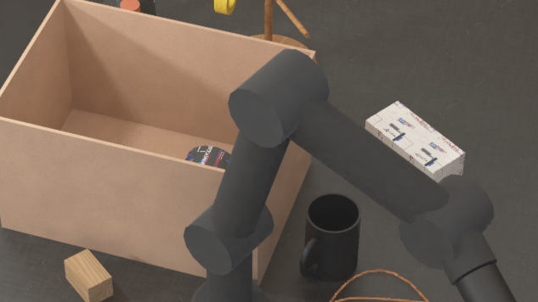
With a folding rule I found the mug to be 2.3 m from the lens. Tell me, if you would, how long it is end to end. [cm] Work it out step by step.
Depth ≈ 230.0 cm (given)
Endpoints: (326, 280), (337, 193)
Span in the image = √((337 − 326)² + (280 − 193)²) = 88 px
Focal length ≈ 1670 px
True span = depth × span in the image / focal length = 230.0 × 88 / 1670 = 12.1 cm
